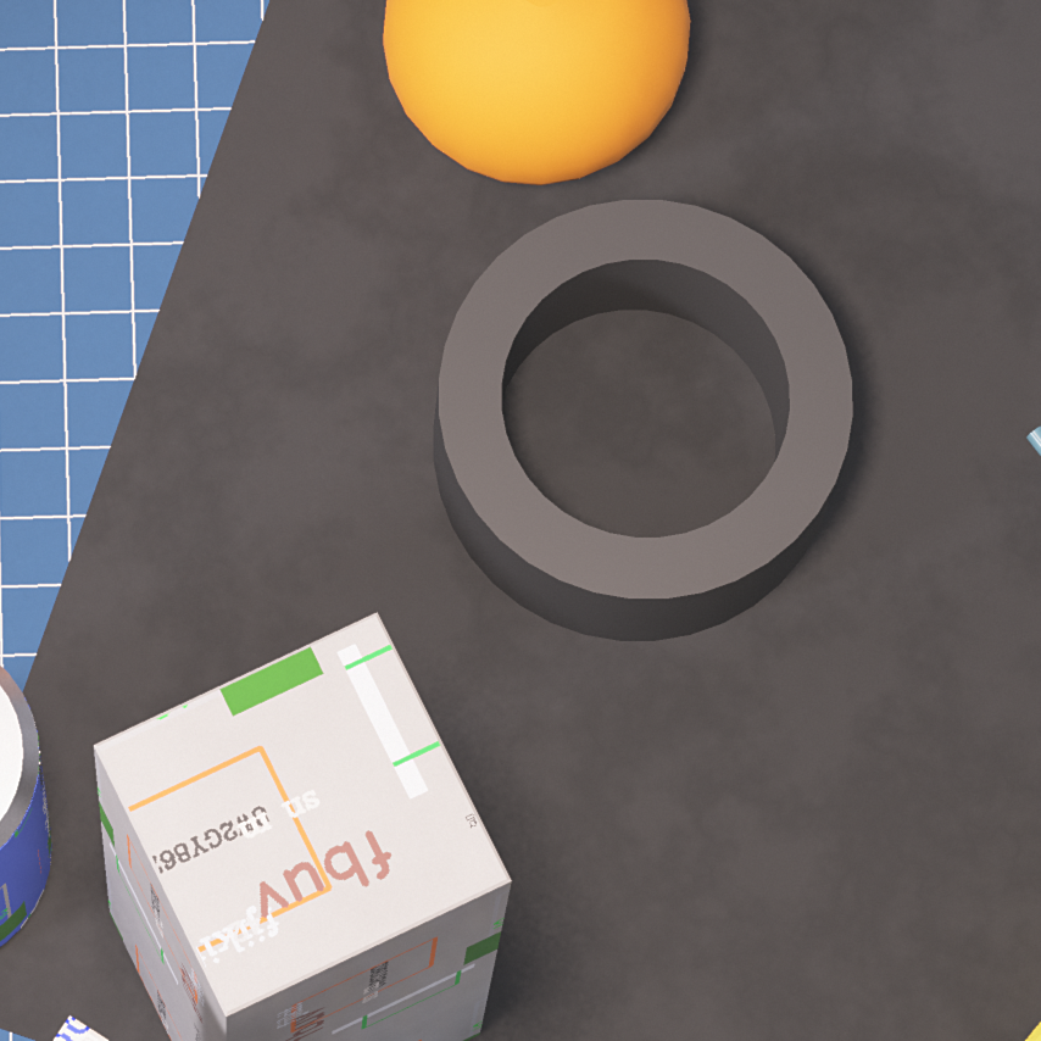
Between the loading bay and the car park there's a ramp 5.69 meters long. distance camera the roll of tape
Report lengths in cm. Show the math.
True size ≈ 10.8 cm
Opposite edges: (444, 352), (833, 487)
Size in the image = sqrt((833 - 444)^2 + (487 - 352)^2) = 412 px
Focal length ≈ 6630 px
Depth = focal length * true size / size in the image = 6630 * 10.8 / 412 = 173.8 cm
